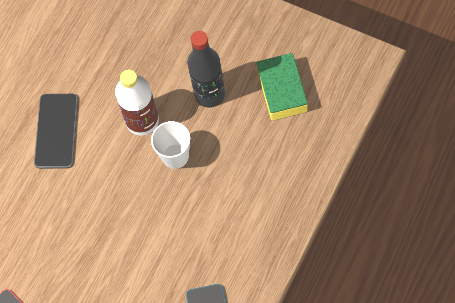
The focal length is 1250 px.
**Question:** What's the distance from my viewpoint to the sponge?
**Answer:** Roughly 2.36 metres.

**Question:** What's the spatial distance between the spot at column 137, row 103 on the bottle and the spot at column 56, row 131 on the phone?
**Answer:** Roughly 0.22 metres.

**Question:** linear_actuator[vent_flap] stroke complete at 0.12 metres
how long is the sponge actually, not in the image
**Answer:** Roughly 0.12 metres.

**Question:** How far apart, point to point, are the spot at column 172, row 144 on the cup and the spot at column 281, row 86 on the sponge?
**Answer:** Roughly 0.23 metres.

